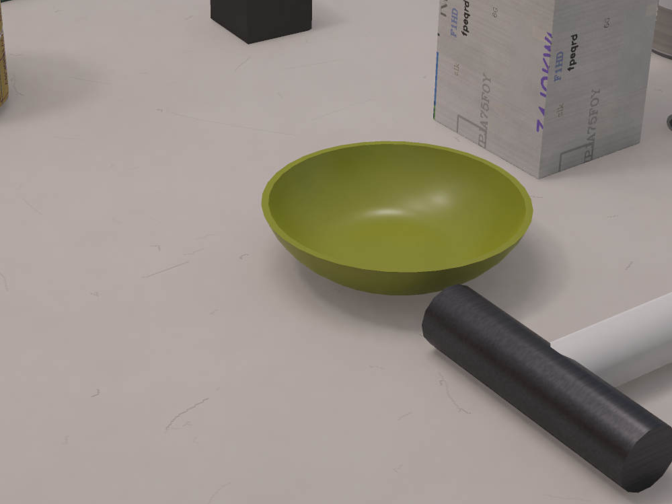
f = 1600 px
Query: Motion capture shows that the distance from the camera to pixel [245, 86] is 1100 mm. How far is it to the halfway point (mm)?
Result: 550 mm
